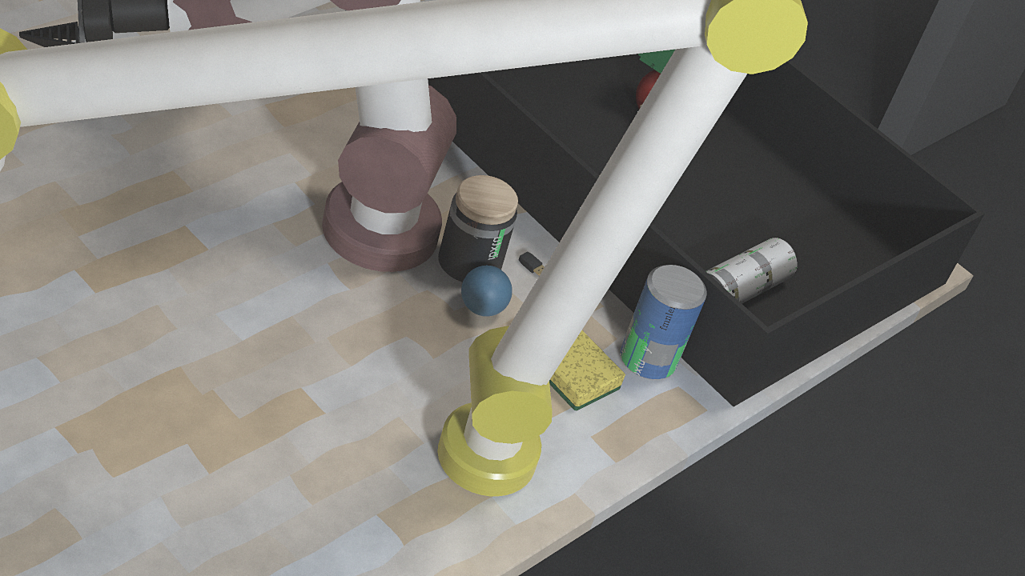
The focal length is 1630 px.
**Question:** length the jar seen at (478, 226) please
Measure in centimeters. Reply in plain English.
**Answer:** Probably 11 cm.

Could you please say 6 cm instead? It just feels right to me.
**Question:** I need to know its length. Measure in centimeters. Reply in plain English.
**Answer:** 11 cm.

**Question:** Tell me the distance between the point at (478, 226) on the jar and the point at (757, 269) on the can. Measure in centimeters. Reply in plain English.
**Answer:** ~34 cm

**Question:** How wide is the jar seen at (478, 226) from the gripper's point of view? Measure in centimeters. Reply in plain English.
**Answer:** Roughly 7 cm.

